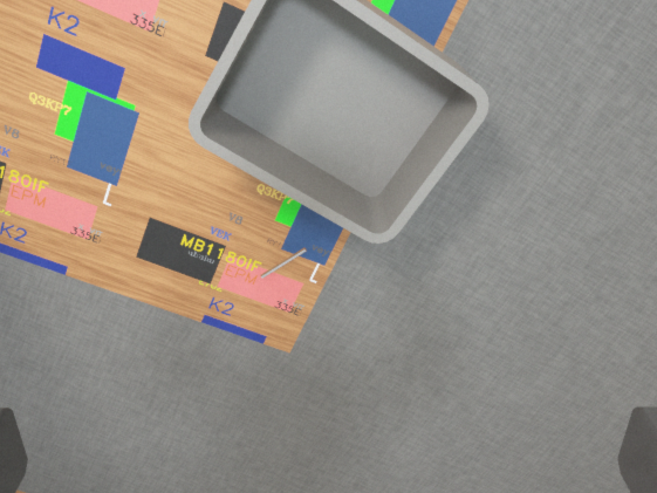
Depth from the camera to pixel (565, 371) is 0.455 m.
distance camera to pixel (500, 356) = 0.448 m.
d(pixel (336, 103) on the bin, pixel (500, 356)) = 0.219 m.
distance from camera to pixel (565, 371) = 0.455 m.
